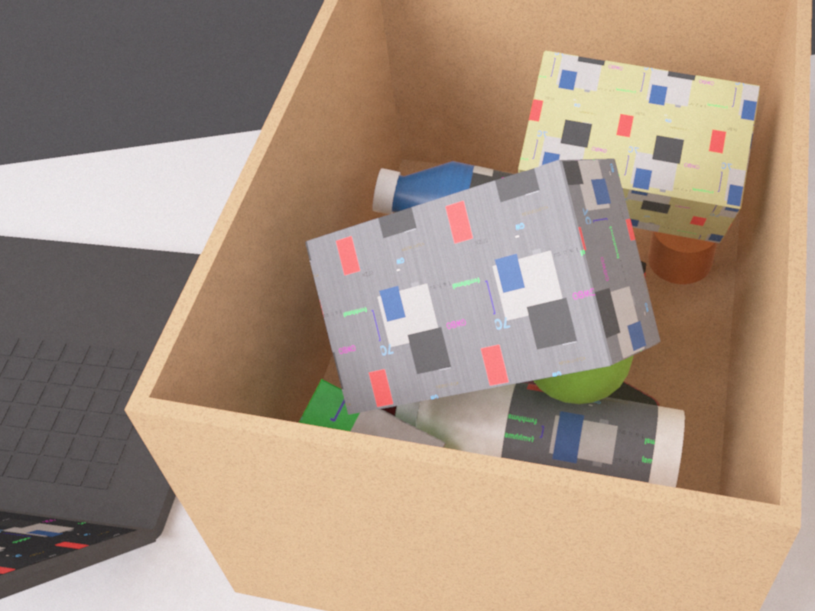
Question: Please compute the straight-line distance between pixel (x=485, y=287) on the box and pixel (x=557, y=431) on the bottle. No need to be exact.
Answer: 5 in.

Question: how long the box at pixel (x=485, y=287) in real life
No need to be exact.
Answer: 7 in.

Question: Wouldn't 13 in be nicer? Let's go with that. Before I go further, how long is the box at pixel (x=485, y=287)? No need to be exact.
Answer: 7 in.

